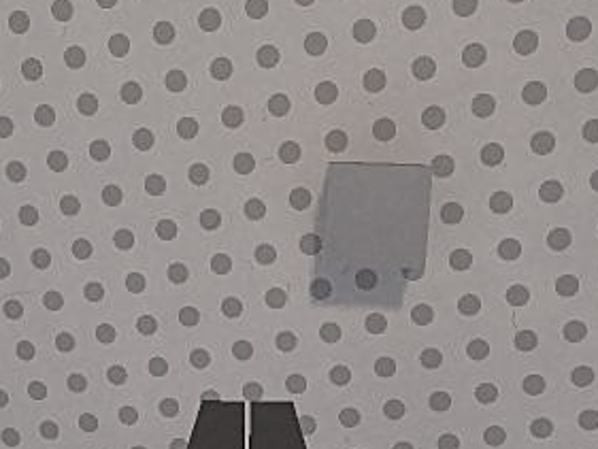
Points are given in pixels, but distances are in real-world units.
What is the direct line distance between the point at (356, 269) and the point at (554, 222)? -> About 6 centimeters.
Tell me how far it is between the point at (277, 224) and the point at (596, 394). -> About 11.2 centimeters.
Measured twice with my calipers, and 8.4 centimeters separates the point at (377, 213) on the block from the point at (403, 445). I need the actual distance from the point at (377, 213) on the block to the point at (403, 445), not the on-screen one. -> 8.4 centimeters.
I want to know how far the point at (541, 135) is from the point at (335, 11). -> About 7.1 centimeters.
